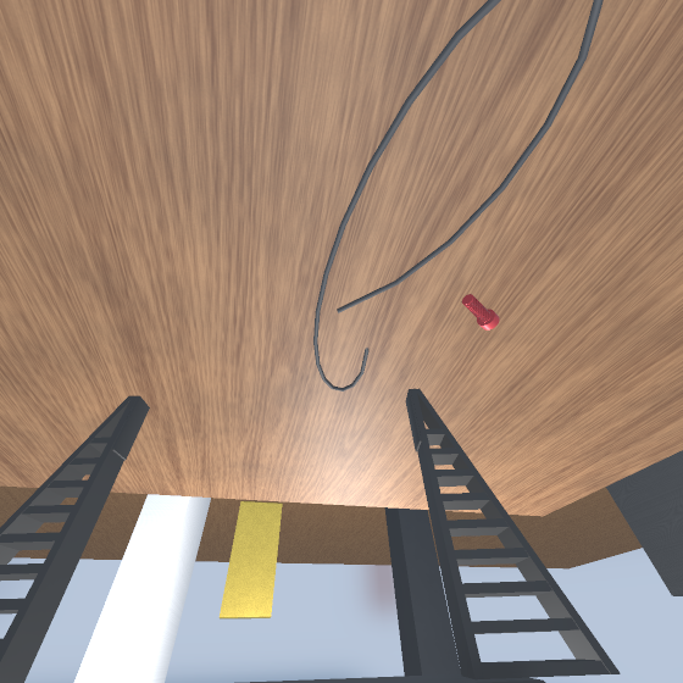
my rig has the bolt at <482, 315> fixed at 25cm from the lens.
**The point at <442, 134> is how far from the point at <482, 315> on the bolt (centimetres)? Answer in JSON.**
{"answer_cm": 13.3}

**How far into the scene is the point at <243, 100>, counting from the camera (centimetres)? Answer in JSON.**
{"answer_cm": 16}

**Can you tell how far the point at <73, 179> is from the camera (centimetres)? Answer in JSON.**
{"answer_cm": 18.4}

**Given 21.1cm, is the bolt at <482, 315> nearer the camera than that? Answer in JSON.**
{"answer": false}

